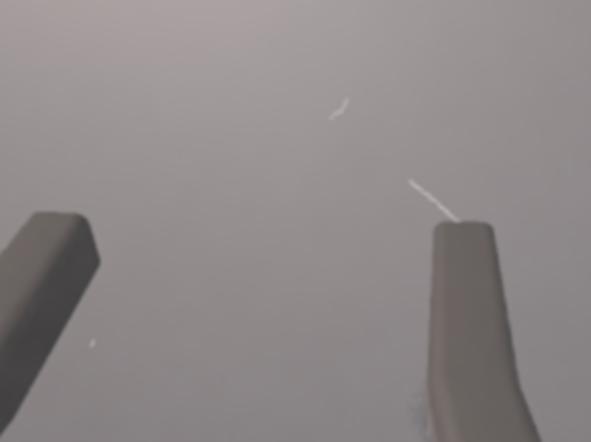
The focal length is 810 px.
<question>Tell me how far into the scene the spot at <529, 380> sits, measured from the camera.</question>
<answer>The spot at <529, 380> has a depth from the camera of 16.1 centimeters.</answer>
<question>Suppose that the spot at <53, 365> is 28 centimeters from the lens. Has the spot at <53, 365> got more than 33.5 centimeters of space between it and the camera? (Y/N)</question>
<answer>N</answer>
